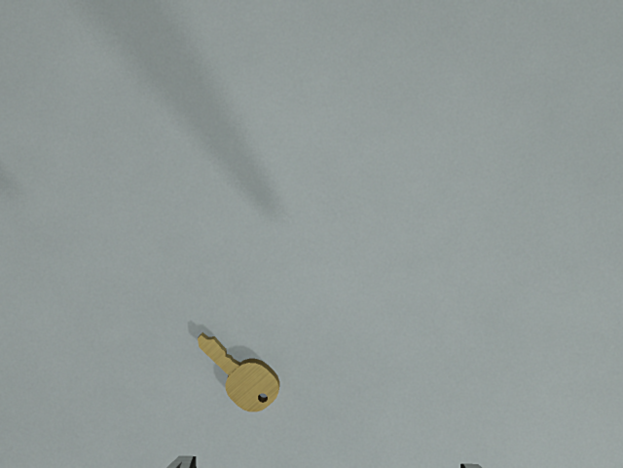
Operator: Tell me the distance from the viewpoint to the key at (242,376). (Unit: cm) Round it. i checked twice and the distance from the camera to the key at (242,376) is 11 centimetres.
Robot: 11 centimetres
